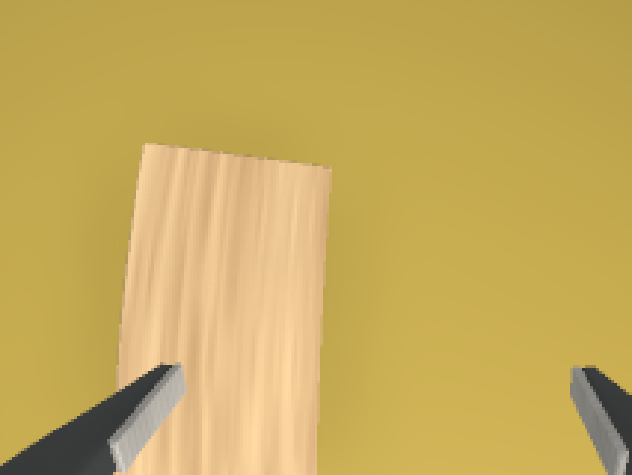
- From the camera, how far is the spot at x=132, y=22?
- 19.8cm
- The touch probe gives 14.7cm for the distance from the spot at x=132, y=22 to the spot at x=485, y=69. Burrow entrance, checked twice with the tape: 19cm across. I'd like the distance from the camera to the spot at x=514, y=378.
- 20.1cm
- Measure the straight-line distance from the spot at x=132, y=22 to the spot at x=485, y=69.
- 14.7cm
